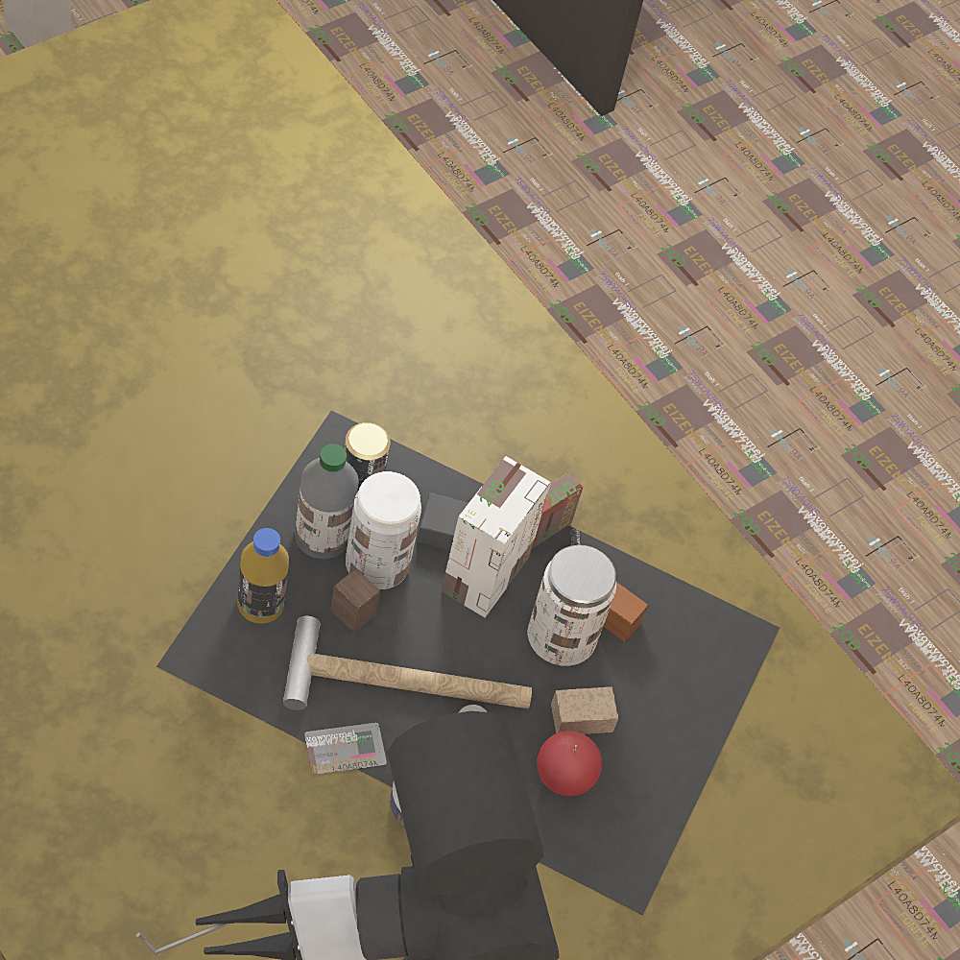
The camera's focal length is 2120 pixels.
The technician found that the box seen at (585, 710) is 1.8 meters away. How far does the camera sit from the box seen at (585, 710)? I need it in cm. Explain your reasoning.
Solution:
Depth = 180.0 cm (your figure)
No estimate is needed, so the answer is 180.0 cm.
